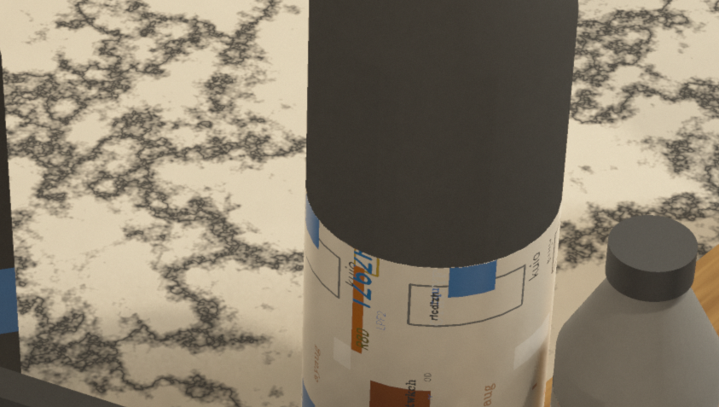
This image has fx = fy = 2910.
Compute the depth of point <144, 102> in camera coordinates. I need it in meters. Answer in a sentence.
It's roughly 1.29 metres from the lens.
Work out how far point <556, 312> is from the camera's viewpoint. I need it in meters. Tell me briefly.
1.186 metres, roughly.
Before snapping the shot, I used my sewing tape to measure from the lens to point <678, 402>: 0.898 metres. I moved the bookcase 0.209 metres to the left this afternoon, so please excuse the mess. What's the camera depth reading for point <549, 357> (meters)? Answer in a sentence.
The camera is 1.067 metres from point <549, 357>.
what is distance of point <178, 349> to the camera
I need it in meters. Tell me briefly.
Depth: 1.066 metres.
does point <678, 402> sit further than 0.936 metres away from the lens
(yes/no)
No.
